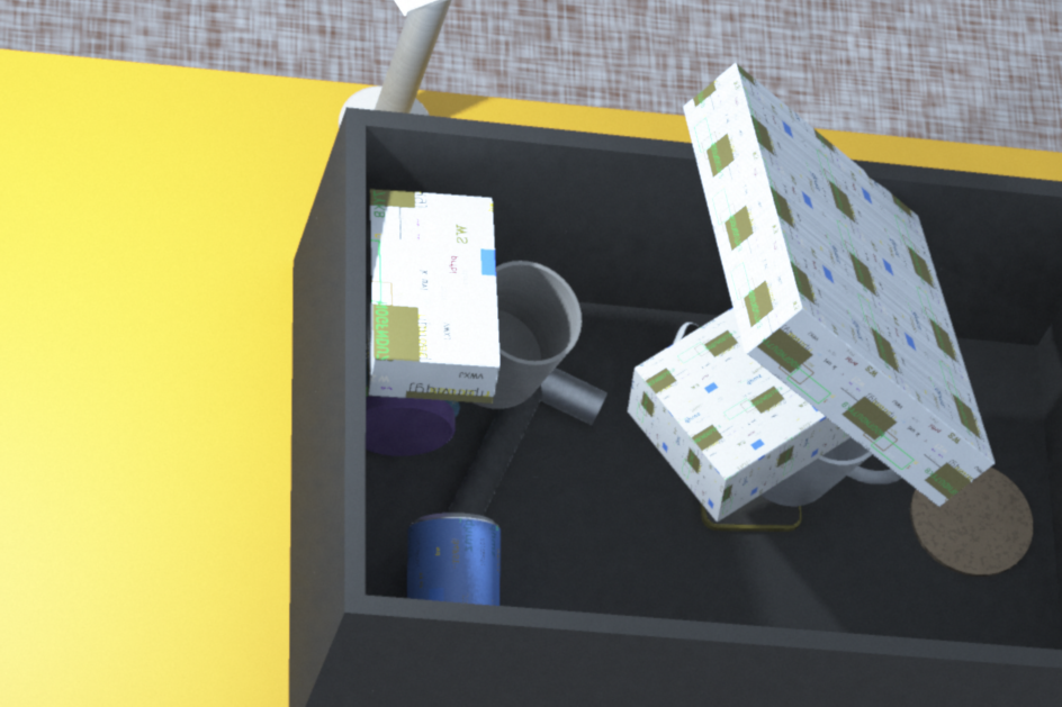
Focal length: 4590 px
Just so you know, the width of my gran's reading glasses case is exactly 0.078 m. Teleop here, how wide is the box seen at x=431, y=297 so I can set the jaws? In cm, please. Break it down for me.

Depth ≈ 320.8 cm
Edge pixels: (366, 296), (495, 296)
Span in the image = 495 - 366 = 129 px
Actual span = depth · span in the image / focal length = 320.8 · 129 / 4590 = 9.0 cm
